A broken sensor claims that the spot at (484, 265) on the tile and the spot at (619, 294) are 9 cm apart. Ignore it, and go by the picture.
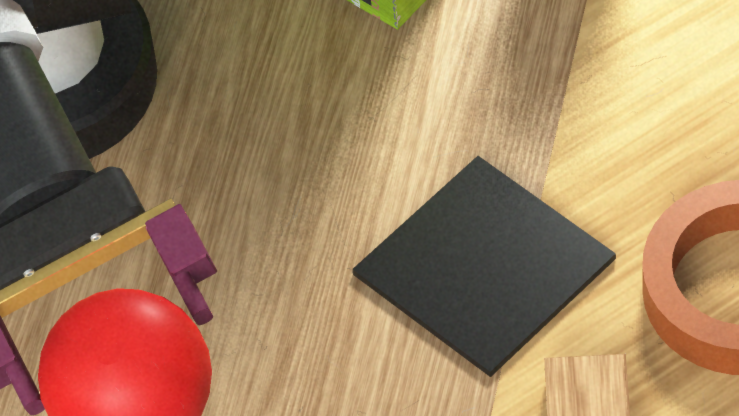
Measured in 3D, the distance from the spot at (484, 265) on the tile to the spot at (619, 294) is 7 cm.
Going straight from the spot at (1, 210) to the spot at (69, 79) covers 30 cm.
